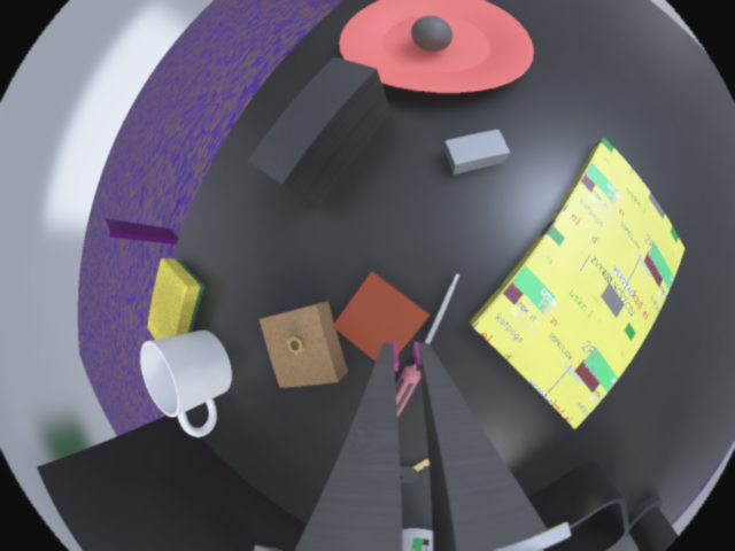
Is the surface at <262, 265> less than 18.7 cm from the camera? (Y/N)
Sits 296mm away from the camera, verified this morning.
N
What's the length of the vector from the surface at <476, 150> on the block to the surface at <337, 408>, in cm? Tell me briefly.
32 cm
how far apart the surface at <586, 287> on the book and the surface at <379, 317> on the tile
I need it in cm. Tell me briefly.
Straight line: 21.7 cm.
